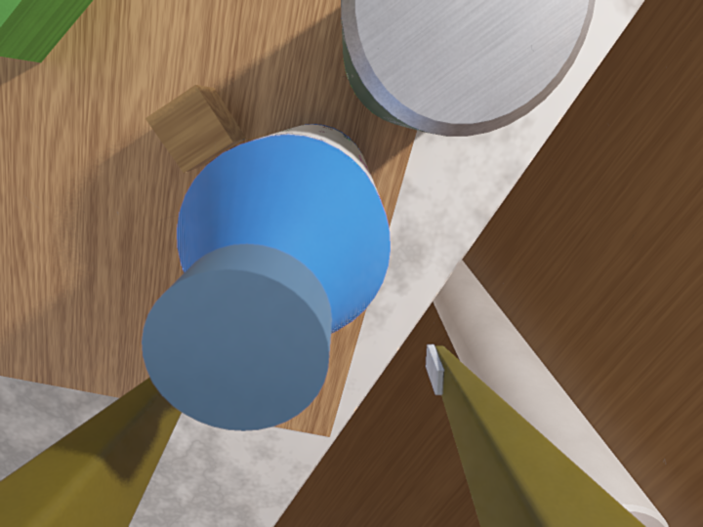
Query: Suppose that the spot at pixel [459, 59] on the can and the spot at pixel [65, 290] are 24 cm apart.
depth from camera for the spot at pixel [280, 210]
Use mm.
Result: 82
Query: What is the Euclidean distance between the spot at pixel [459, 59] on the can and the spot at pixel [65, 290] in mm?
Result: 240
